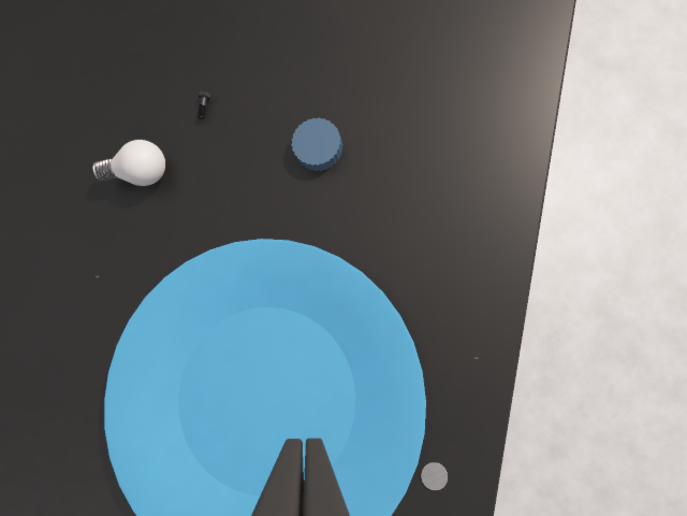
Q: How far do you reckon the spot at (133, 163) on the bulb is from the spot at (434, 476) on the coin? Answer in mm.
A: That's roughly 336mm.
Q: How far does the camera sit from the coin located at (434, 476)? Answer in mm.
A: Estimated at 367mm.
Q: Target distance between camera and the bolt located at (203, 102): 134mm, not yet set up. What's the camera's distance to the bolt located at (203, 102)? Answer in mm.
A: About 436mm from the camera.
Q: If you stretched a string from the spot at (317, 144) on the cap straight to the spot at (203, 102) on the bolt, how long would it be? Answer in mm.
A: They're about 113mm apart.
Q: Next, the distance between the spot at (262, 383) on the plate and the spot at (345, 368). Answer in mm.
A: roughly 67mm
